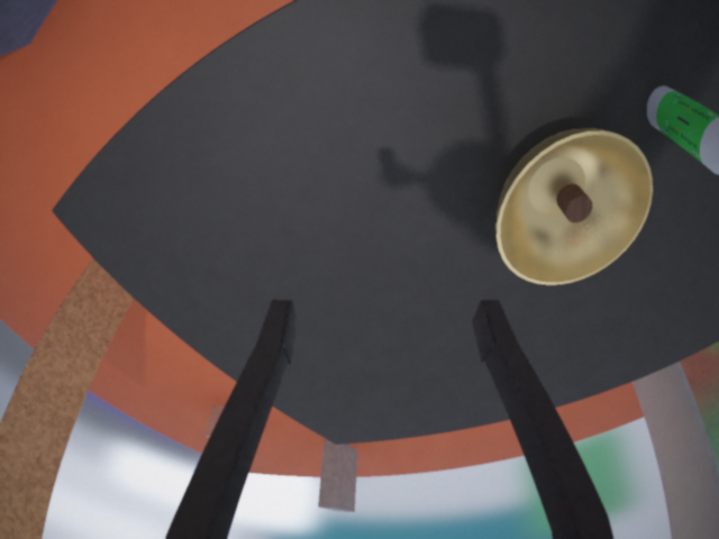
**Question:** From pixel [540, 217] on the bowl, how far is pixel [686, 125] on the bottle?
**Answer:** approximately 17.9 cm

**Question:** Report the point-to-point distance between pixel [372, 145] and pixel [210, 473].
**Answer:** approximately 25.7 cm

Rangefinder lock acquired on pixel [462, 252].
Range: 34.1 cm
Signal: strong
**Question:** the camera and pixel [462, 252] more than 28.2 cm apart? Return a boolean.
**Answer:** true

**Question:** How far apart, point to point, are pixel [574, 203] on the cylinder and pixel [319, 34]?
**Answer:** approximately 26.3 cm

